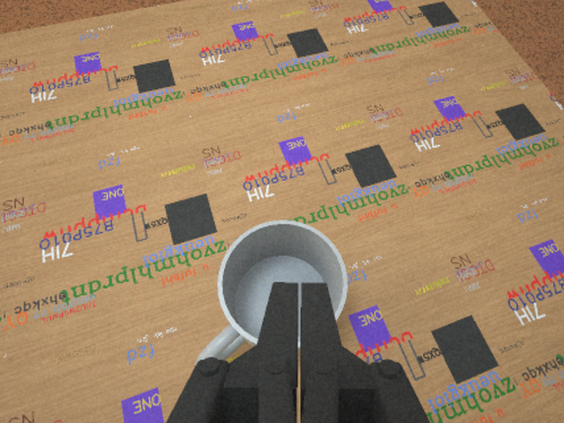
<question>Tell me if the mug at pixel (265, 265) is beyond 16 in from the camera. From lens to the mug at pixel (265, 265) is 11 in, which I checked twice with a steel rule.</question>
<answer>No.</answer>
